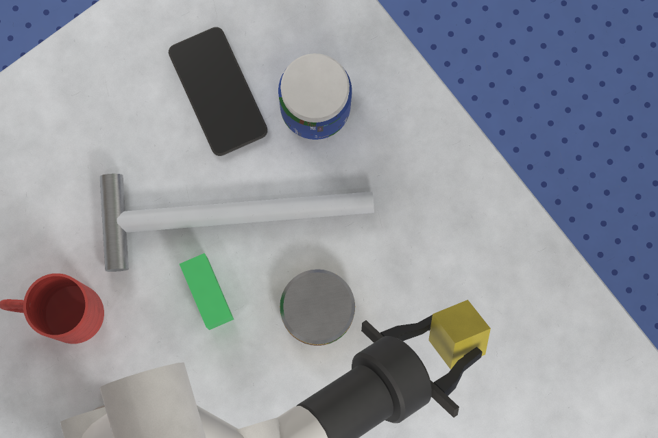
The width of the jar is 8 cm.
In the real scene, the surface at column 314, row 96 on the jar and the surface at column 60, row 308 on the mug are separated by 38 cm, point to point.
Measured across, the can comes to 9 cm.
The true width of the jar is 8 cm.
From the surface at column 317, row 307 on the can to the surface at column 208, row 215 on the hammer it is 17 cm.
